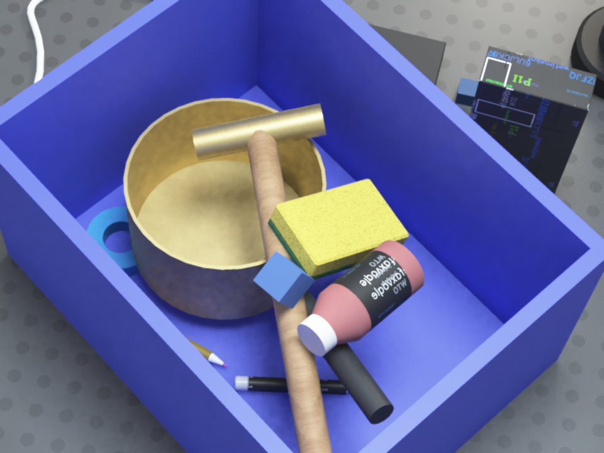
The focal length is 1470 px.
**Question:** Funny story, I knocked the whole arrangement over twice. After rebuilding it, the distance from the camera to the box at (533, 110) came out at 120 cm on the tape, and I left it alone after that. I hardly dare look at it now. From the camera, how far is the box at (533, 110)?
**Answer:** 120 cm

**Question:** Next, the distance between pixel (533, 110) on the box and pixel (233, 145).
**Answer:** approx. 24.7 cm

